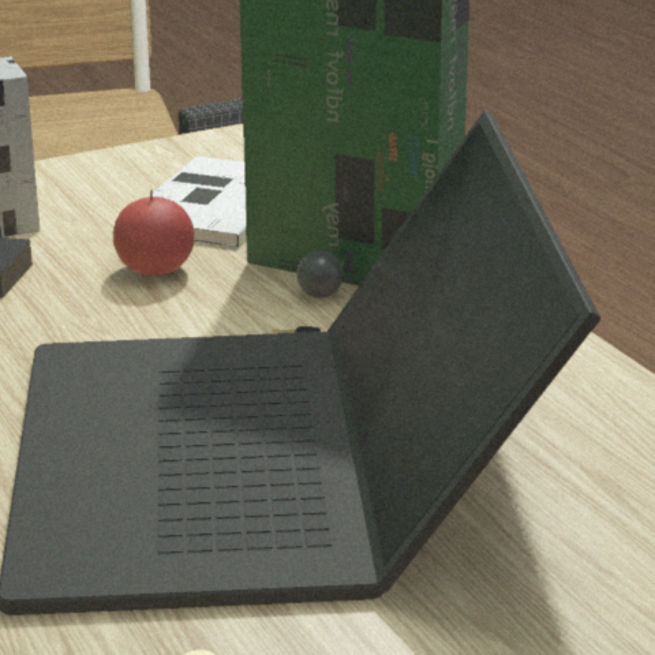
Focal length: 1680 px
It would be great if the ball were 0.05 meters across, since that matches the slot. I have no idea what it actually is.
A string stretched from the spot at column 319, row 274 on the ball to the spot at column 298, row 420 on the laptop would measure 0.22 meters.
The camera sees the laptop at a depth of 1.22 meters.
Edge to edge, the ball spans 0.04 meters.
